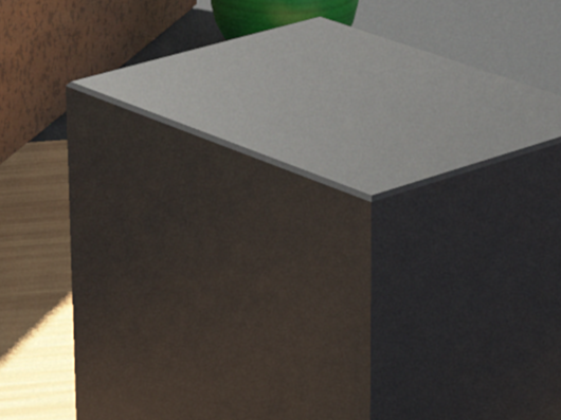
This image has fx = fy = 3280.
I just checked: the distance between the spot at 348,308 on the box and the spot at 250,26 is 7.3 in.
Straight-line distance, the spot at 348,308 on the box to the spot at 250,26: 7.3 in.
